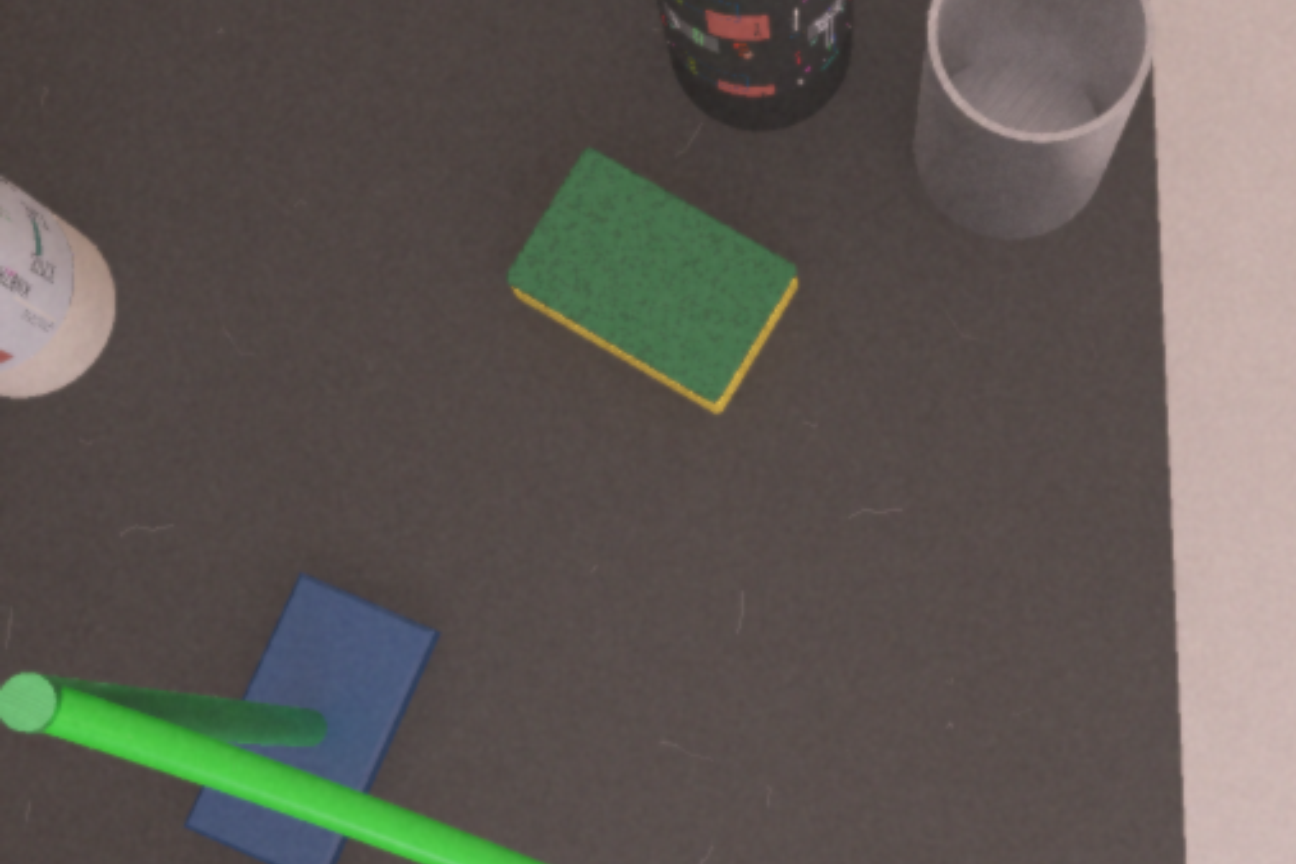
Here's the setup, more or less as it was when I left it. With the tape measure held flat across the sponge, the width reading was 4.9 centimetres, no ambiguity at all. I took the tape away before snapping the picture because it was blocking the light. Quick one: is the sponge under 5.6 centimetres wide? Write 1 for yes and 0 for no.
1
